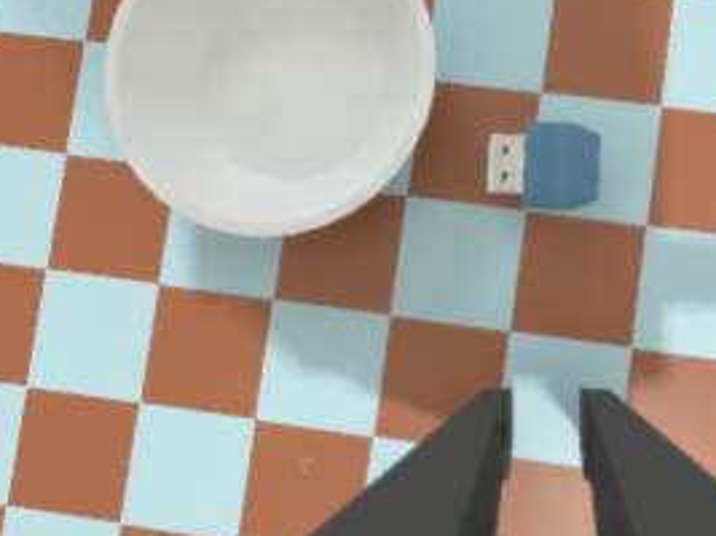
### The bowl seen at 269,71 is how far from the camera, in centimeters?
16.7 cm

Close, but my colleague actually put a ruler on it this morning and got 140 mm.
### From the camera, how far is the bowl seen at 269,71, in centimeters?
14 cm

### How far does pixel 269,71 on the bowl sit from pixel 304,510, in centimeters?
9.3 cm

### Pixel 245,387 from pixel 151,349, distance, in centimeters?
2.2 cm

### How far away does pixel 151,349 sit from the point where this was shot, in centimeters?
15 cm

